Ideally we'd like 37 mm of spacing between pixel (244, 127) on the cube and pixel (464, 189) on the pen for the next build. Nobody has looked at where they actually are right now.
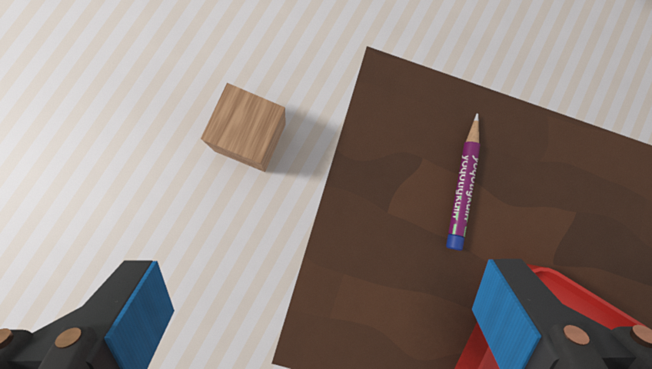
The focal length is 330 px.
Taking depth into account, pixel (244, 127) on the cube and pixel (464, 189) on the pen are 157 mm apart.
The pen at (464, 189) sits 234 mm from the camera.
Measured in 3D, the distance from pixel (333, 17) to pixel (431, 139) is 118 mm.
